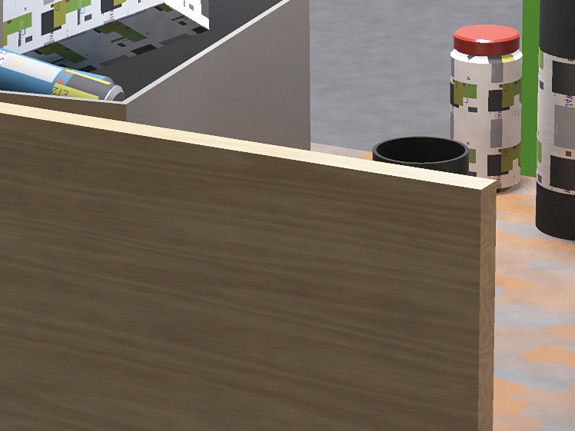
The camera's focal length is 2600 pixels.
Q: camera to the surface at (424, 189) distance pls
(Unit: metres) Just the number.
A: 1.48
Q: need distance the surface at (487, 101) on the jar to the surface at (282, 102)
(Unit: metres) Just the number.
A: 0.18
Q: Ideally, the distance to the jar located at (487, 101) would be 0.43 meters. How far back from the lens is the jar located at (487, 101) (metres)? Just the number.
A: 2.25
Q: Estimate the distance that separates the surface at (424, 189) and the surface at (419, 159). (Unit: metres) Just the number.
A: 0.7
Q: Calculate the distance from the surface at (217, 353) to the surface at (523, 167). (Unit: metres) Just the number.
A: 2.15
